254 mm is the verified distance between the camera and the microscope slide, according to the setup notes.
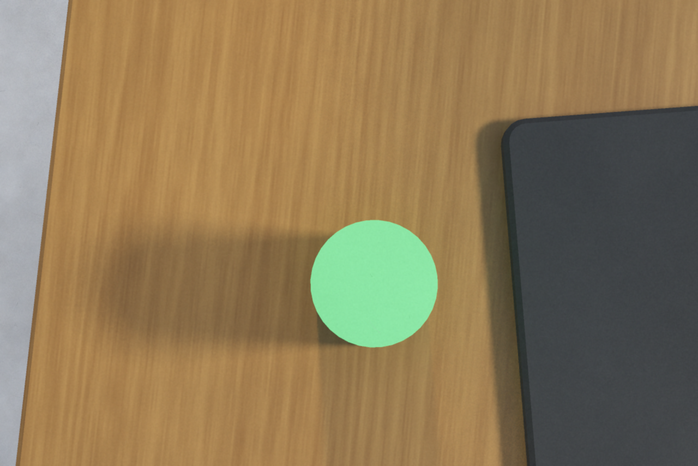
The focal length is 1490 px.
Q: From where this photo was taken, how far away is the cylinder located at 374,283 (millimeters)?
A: 471 mm
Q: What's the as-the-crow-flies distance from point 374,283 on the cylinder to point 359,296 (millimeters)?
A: 6 mm
